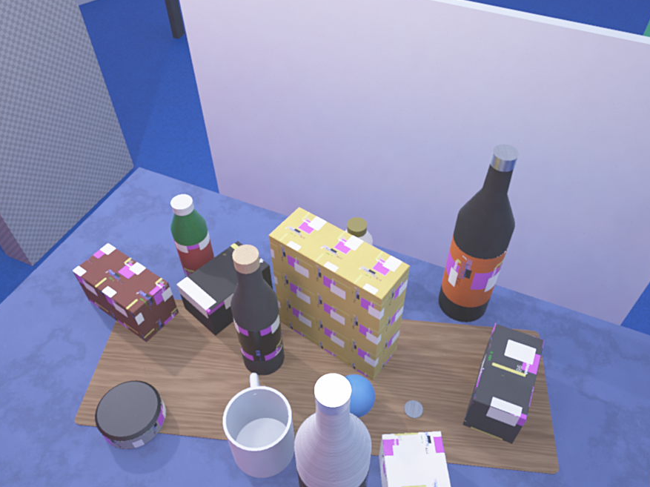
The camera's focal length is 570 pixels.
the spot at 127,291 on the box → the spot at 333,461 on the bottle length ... 43.9 centimeters
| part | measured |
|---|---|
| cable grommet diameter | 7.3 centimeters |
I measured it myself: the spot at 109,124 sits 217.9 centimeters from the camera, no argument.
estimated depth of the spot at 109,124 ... 217.9 centimeters
